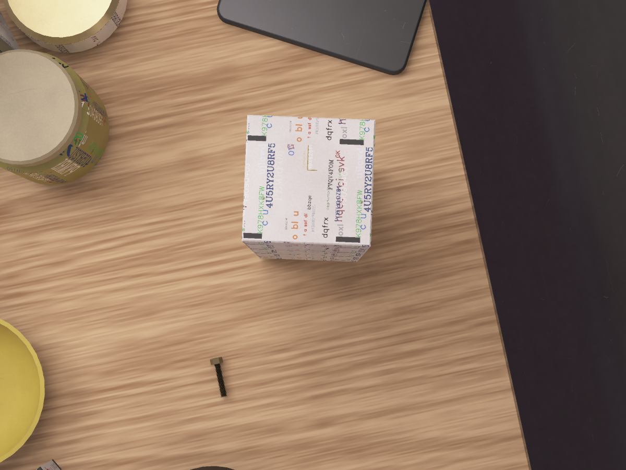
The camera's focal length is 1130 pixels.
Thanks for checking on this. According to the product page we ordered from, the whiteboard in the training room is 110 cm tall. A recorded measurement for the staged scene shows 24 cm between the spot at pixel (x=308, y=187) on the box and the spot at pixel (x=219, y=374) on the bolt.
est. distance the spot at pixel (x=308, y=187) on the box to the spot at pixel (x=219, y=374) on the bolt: 24 cm.
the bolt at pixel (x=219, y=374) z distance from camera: 80.7 cm.
